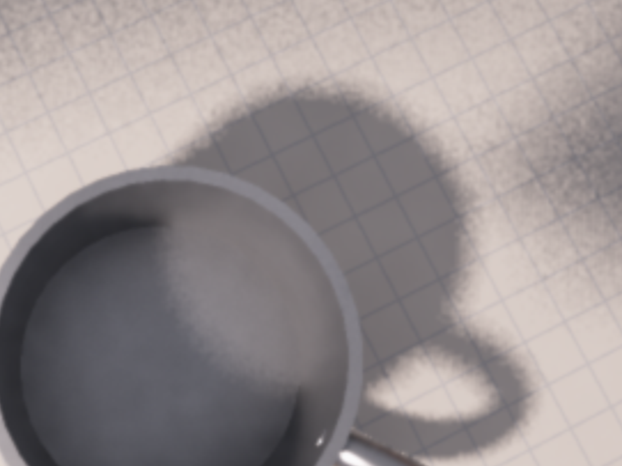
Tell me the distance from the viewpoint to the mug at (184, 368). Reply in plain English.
I'd say 34.4 centimeters.

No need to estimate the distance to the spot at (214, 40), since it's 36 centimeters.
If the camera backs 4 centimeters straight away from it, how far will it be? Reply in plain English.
Going by the figure you gave, it's 40 centimeters.

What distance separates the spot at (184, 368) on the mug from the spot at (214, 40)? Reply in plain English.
Straight line: 8.9 centimeters.

